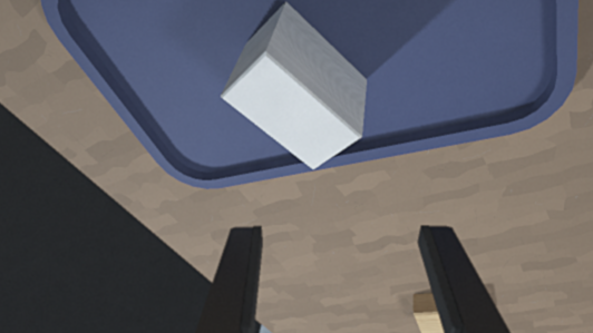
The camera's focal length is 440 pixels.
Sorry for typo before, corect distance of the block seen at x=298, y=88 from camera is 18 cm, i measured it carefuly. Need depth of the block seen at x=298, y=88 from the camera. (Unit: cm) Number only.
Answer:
18
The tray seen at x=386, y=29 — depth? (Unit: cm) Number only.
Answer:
20.7
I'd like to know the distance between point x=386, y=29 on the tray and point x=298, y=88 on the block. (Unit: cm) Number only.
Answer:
5.8
